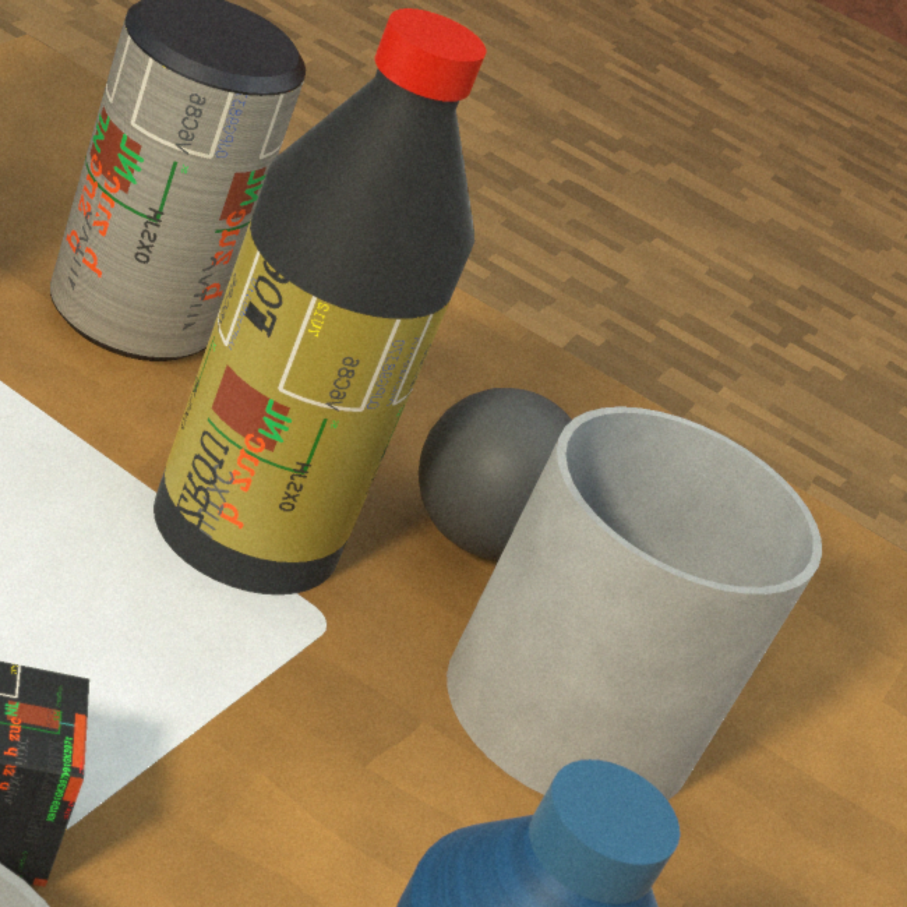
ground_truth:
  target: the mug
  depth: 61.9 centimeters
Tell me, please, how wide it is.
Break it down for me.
Depth ≈ 61.9 cm (as stated)
Edges: (504, 550), (751, 674)
Size in pixels = √((751 − 504)² + (674 − 550)²) = 276 px
Focal length ≈ 1990 px
Actual size = depth × size in pixels / focal length = 61.9 × 276 / 1990 = 8.6 cm
